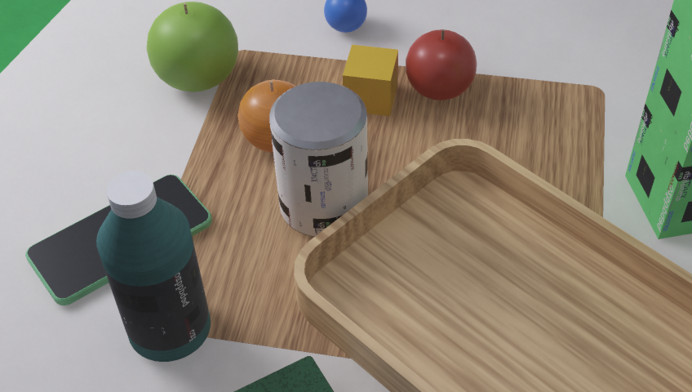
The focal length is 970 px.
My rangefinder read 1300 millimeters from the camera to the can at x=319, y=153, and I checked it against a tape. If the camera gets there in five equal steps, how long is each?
260 millimeters
